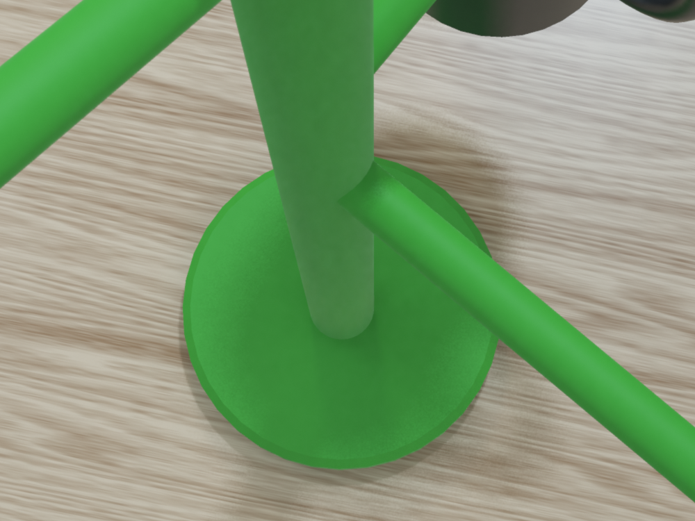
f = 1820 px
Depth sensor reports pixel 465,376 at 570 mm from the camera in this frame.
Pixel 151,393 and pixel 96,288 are 39 mm apart.
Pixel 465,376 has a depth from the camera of 570 mm.
